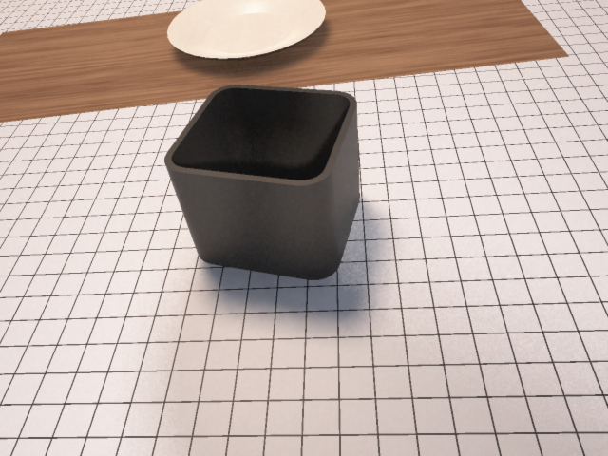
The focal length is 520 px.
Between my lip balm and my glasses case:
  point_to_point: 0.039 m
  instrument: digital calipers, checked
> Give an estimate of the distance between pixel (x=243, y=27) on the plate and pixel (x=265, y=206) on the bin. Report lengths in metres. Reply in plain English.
Around 0.378 m, point to point.
